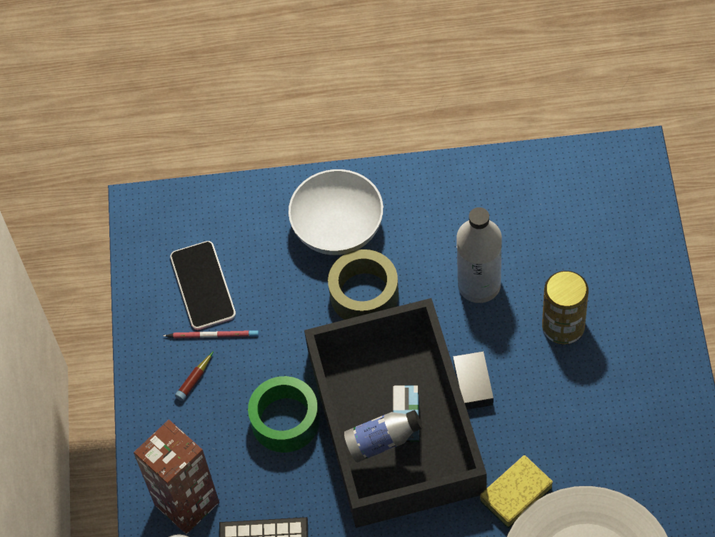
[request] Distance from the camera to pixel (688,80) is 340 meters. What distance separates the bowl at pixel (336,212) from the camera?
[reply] 3.02 meters
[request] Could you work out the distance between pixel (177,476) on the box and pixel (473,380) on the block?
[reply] 0.5 meters
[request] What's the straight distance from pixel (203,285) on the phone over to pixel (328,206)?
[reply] 0.24 meters
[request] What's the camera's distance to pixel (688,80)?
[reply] That 340 meters doesn't fit this picture. I'd estimate 3.89 meters.
